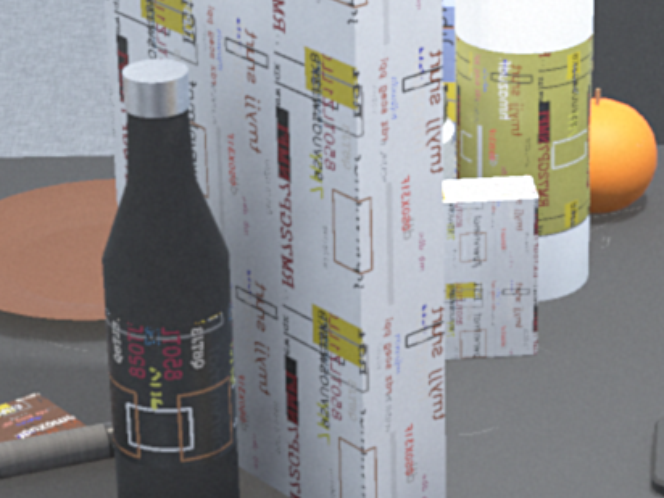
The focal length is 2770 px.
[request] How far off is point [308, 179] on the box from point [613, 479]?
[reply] Roughly 0.23 m in a straight line.
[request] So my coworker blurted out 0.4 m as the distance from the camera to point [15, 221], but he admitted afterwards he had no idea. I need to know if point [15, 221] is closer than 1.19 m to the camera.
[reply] no
